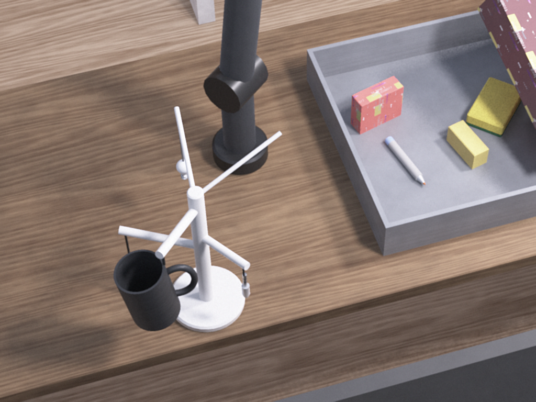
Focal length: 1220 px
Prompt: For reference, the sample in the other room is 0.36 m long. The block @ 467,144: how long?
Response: 0.08 m

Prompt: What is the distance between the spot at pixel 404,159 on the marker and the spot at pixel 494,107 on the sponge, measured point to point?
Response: 0.19 m

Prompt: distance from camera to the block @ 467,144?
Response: 2.01 m

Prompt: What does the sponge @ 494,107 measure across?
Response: 0.07 m

